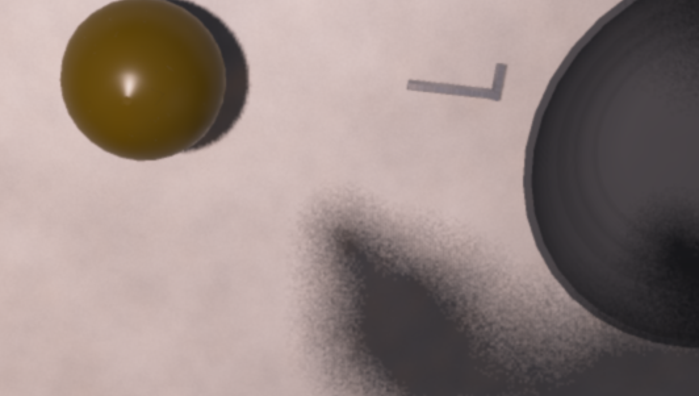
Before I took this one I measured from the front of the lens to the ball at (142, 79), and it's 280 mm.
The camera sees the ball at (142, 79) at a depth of 280 mm.
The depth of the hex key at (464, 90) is 337 mm.
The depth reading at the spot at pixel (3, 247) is 360 mm.
